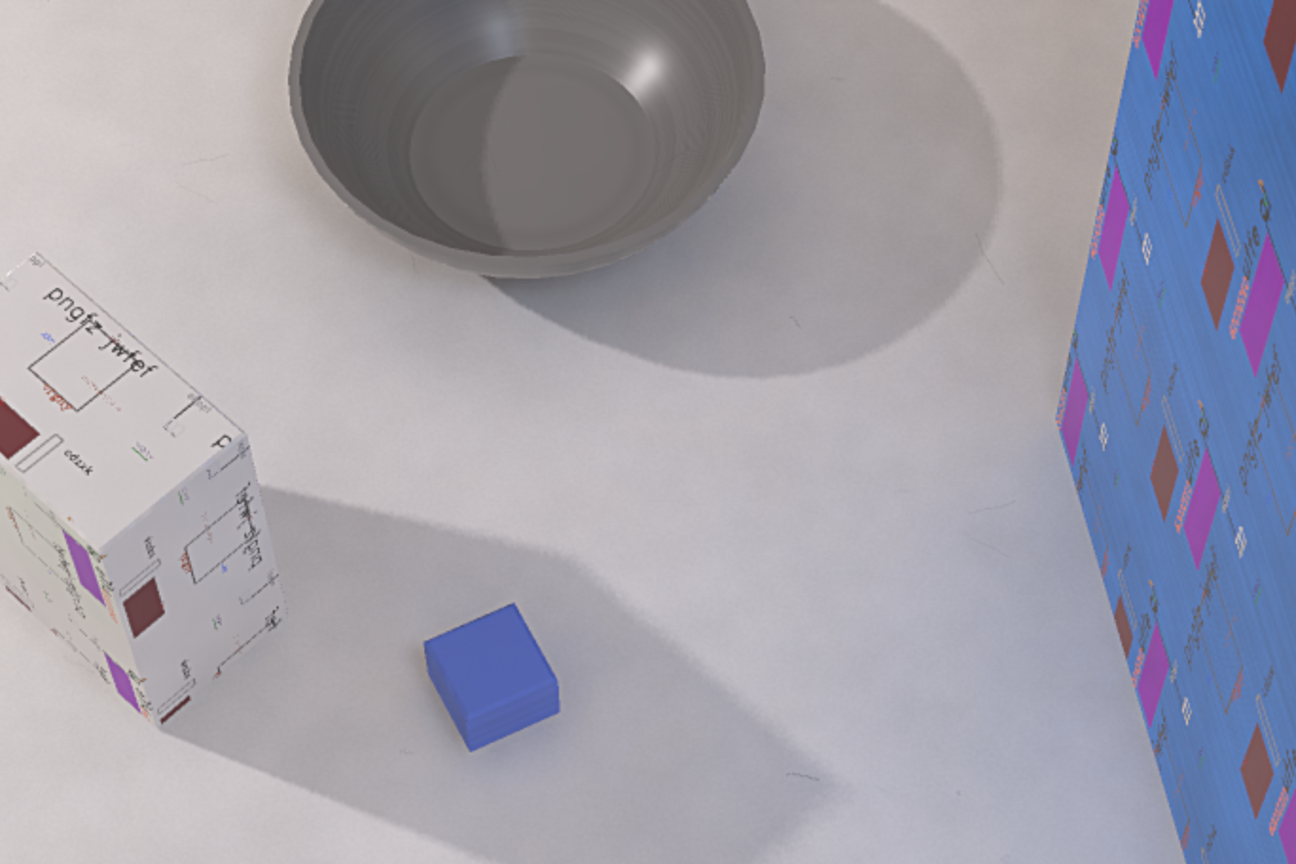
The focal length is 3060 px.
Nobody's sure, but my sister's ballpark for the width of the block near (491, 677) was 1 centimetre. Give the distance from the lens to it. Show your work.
True size: about 2.7 cm
Opposite edges: (441, 699), (542, 654)
Size in the image = sqrt((542 - 441)^2 + (699 - 654)^2) = 111 px
Distance = focal length * true size / size in the image = 3060 * 2.7 / 111 = 74.4 cm
